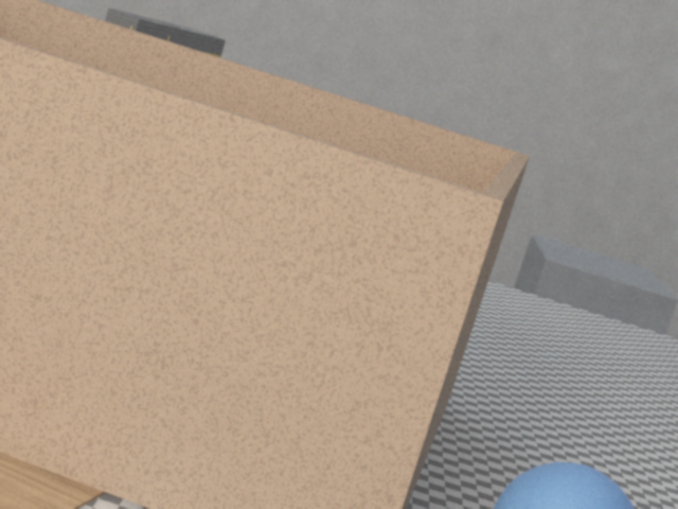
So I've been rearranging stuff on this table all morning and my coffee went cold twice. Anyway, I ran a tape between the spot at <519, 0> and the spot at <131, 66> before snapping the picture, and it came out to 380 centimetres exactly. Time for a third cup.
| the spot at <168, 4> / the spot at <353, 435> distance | 374 centimetres |
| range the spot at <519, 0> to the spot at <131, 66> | 380 centimetres |
